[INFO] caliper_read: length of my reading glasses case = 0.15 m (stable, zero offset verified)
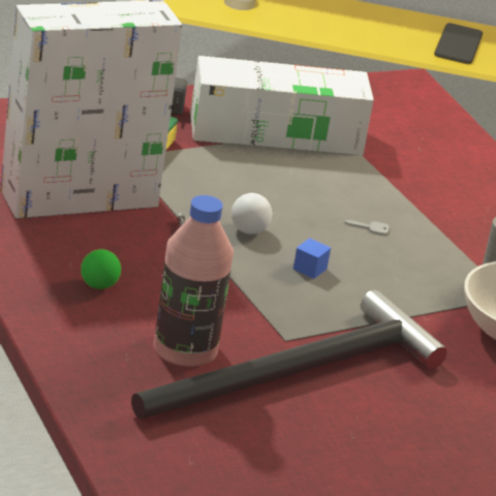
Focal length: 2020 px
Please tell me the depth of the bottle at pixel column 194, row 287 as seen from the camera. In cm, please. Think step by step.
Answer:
Actual size ≈ 17.3 cm
Opposite edges: (182, 365), (208, 195)
Size in the image = √((208 − 182)² + (365 − 195)²) = 172 px
Distance from the camera = focal length × actual size / size in the image = 2020 × 17.3 / 172 = 203.2 cm
